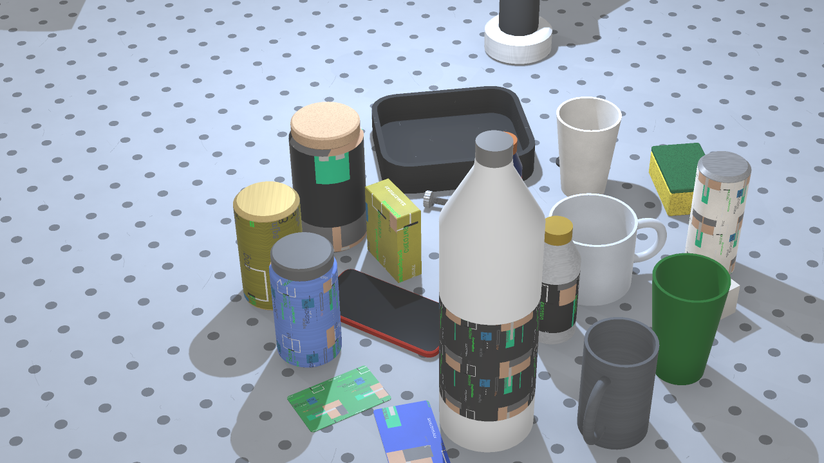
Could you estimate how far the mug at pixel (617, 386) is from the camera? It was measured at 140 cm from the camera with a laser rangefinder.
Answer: 140 cm from the camera.
